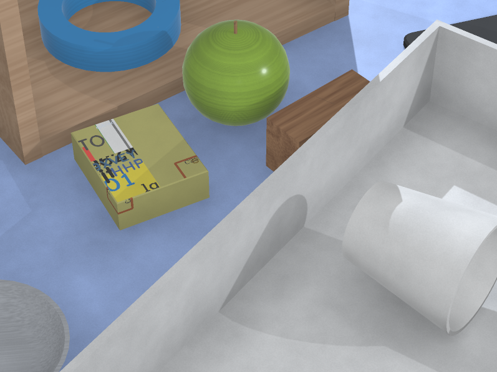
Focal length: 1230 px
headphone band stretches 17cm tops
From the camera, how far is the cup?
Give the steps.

Physical size ≈ 6.8 cm
Endpoints: (399, 297), (447, 200)
Apparent size = √((447 − 399)² + (297 − 200)²) = 108 px
Distance from the camera = focal length × physical size / apparent size = 1230 × 6.8 / 108 = 77.4 cm
